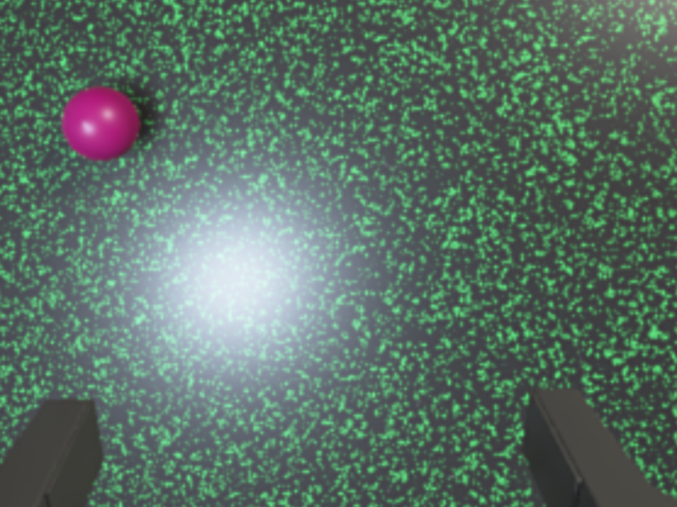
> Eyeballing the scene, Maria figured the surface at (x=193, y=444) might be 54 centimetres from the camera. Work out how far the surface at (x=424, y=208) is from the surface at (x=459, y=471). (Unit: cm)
Approx. 15.3 centimetres
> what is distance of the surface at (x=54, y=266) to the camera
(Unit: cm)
Approx. 39.9 centimetres
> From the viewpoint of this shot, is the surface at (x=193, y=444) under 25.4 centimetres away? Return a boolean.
False
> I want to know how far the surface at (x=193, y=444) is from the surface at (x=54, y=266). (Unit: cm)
Approx. 14.1 centimetres
